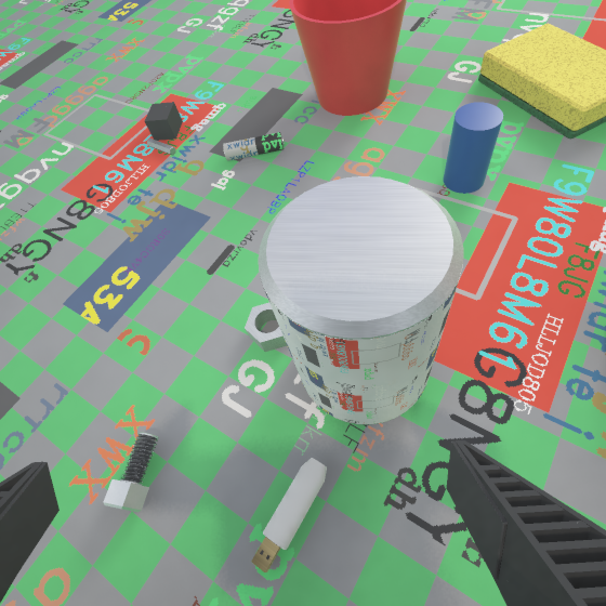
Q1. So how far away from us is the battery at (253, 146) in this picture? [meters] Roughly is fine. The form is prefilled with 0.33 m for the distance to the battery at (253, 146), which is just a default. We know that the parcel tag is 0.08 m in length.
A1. 0.34

